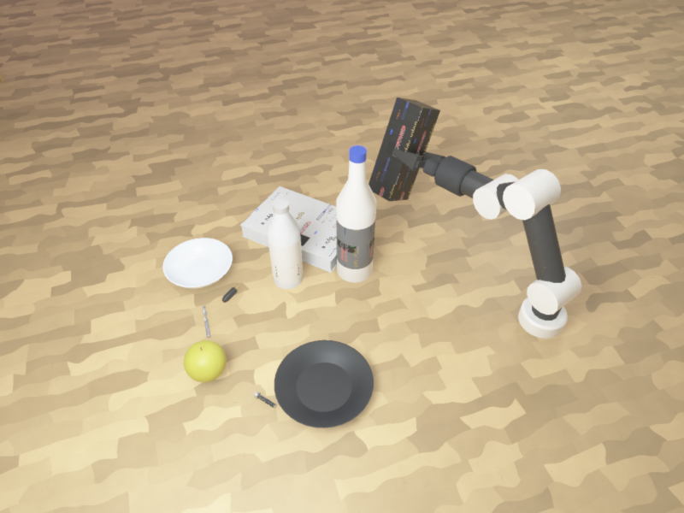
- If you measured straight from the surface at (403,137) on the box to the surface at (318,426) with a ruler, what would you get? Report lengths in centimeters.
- 59.4 centimetres
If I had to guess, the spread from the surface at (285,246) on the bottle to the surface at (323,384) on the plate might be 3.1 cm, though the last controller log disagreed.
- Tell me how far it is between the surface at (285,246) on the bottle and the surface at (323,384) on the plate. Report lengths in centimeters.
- 26.5 centimetres
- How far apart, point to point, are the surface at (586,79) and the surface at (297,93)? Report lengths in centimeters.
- 93.7 centimetres
